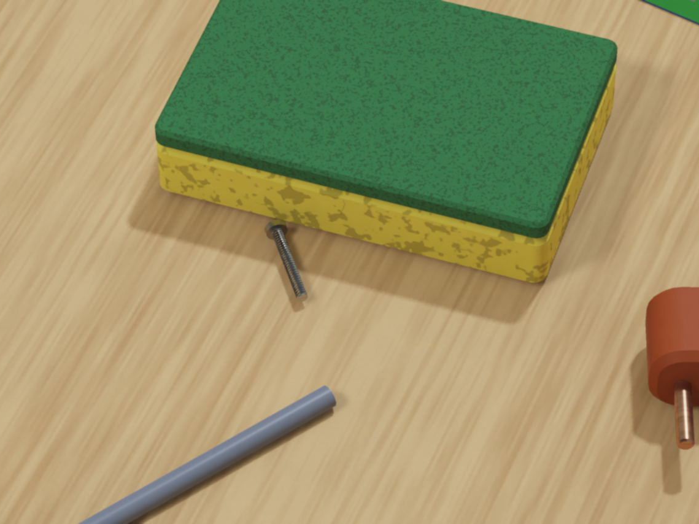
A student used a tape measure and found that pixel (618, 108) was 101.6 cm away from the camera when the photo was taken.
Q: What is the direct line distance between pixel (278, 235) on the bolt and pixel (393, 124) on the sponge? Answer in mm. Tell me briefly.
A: I get 51 millimeters.
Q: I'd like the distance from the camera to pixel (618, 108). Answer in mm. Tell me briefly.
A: That's 1016 millimeters.
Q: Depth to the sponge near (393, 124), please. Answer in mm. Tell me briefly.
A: Depth: 972 millimeters.
